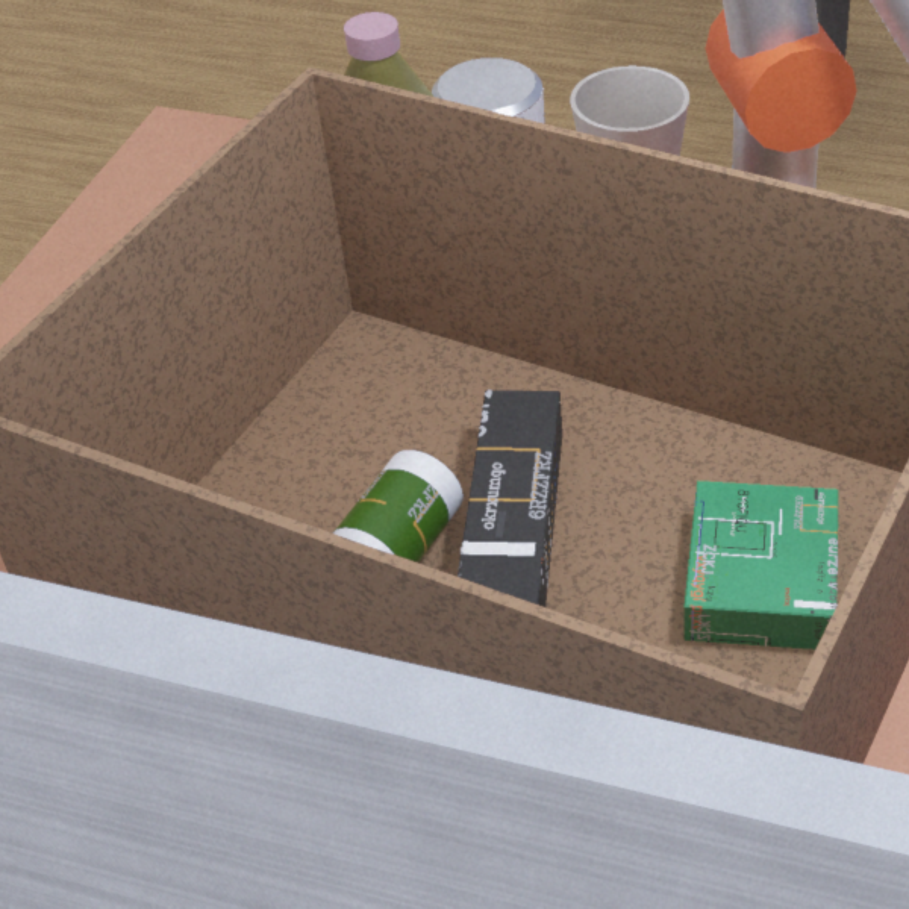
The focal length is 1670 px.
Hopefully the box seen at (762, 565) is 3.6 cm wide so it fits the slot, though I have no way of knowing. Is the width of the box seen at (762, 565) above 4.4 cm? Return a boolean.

True

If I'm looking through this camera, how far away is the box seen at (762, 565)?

Approx. 83.1 cm.

